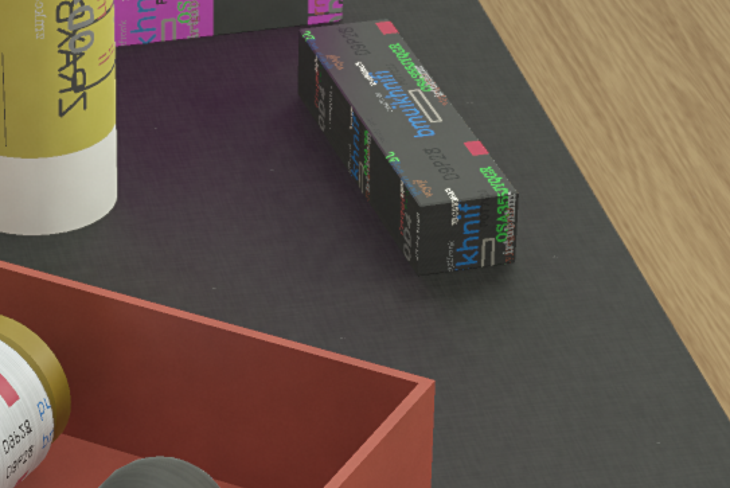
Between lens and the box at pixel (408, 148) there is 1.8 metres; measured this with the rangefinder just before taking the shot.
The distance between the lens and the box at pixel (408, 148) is 1.8 metres.
